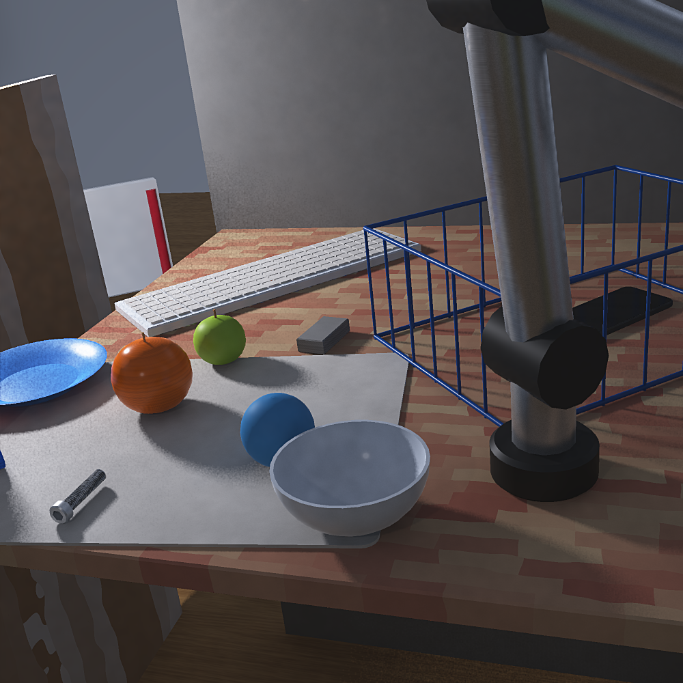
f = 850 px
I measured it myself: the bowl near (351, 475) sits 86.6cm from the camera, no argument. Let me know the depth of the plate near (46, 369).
The depth is 120.8cm.

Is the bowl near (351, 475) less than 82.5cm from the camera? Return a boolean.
False

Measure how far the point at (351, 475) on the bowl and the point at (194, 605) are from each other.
Straight line: 172cm.

